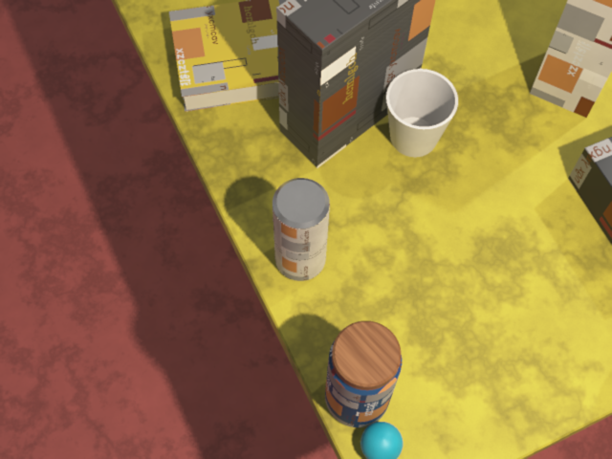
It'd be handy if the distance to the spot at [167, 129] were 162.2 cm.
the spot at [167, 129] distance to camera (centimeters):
189.1
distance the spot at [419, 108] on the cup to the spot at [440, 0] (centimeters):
17.3
